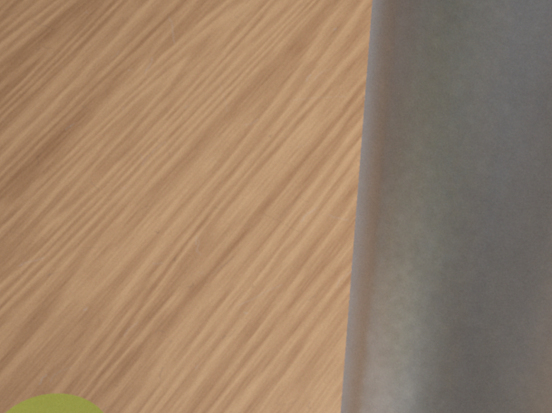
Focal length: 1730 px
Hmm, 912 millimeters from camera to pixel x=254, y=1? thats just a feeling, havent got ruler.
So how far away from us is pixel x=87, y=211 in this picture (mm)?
837 millimeters
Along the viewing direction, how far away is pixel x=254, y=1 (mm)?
961 millimeters
